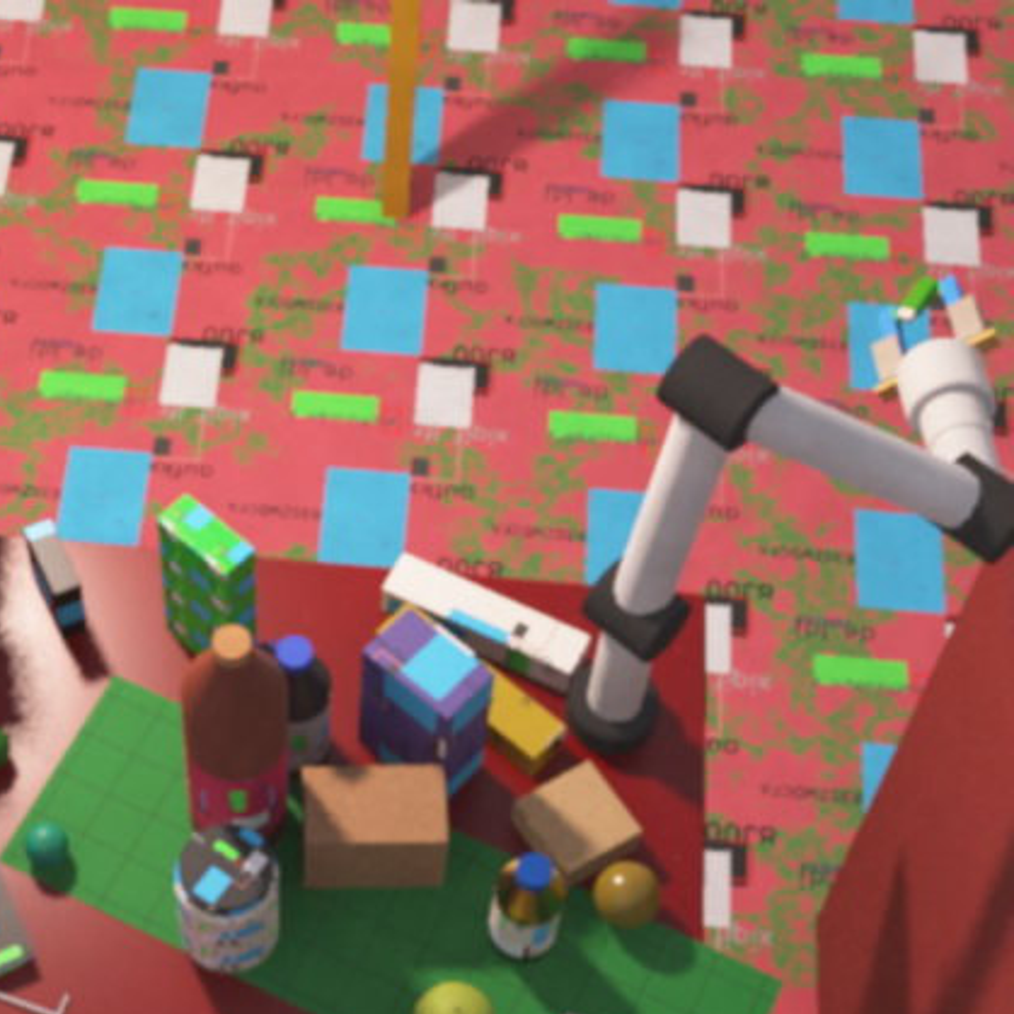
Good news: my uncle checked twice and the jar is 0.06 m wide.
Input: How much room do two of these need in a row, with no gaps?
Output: 0.12 m
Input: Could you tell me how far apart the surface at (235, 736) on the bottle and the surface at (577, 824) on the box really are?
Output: 0.26 m
